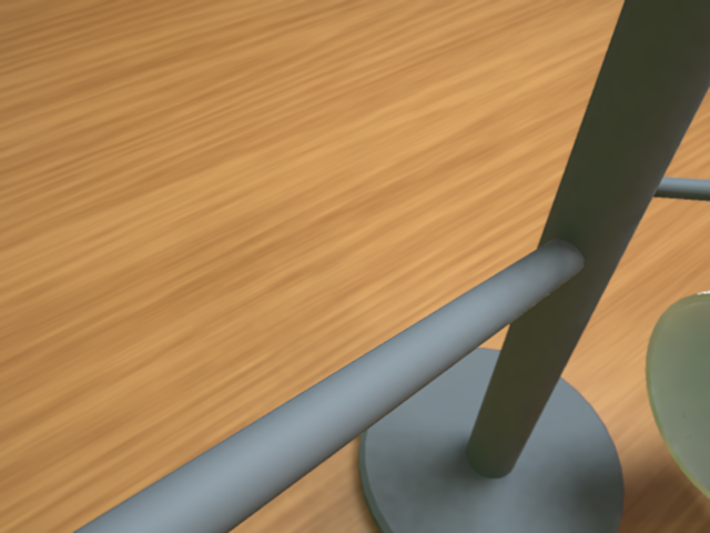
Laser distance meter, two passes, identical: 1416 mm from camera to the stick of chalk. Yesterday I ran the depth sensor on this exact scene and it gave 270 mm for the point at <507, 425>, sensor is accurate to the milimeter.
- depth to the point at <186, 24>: 618 mm
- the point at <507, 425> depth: 270 mm
